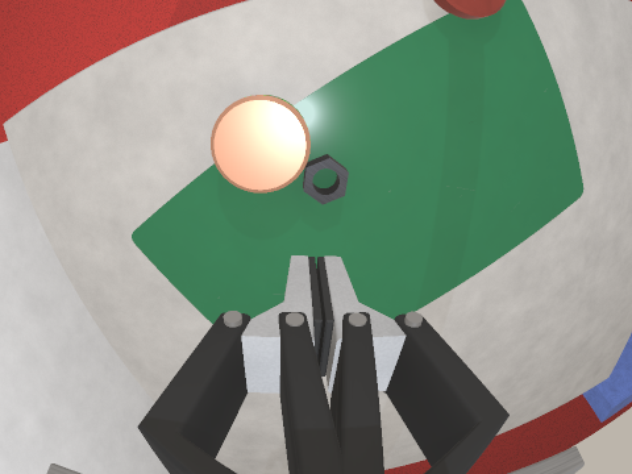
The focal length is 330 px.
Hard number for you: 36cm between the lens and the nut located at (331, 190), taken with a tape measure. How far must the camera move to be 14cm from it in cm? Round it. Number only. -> 22
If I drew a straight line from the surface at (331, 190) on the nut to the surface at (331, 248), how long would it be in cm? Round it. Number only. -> 8
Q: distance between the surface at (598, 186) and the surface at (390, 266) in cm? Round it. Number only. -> 40
